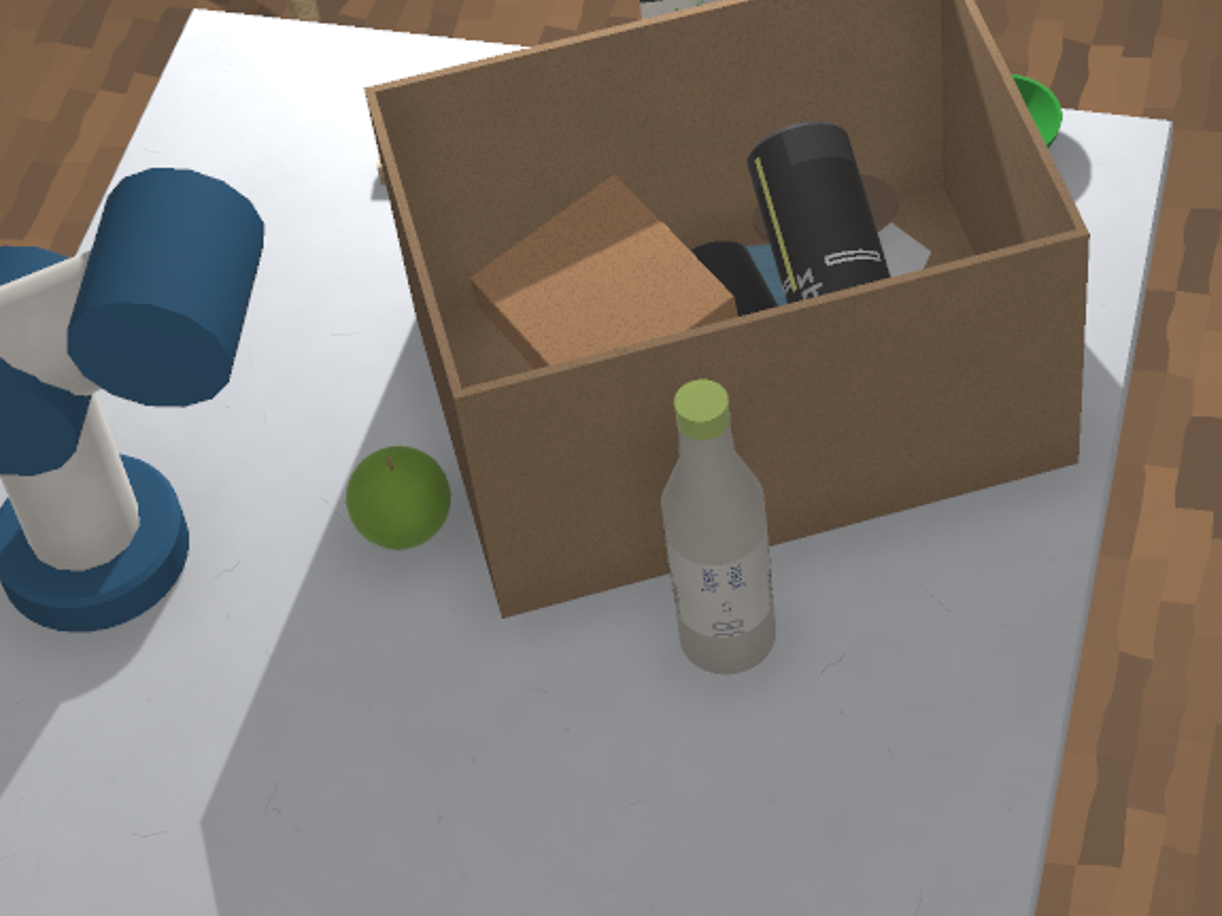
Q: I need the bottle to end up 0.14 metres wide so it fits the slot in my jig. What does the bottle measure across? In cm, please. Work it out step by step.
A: Depth ≈ 167.7 cm
Edge pixels: (666, 531), (765, 522)
Span in pixels = √((765 − 666)² + (531 − 522)²) = 99 px
Focal length ≈ 2910 px
Physical span = depth × span in pixels / focal length = 167.7 × 99 / 2910 = 5.7 cm
